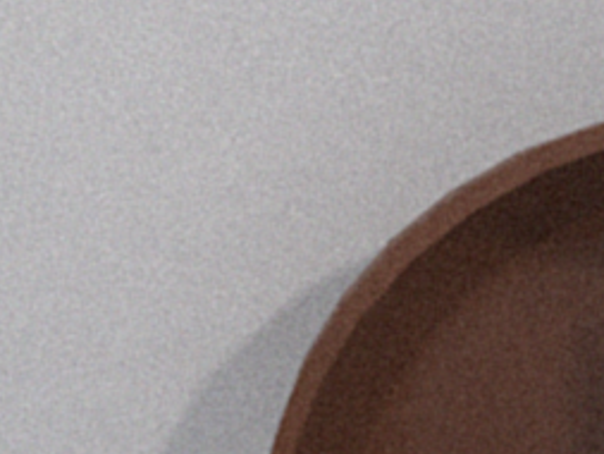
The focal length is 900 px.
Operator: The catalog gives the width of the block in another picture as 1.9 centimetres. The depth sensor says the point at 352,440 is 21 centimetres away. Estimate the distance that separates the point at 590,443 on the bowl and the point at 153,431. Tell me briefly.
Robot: Straight line: 11.2 centimetres.
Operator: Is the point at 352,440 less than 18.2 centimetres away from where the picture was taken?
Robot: No.
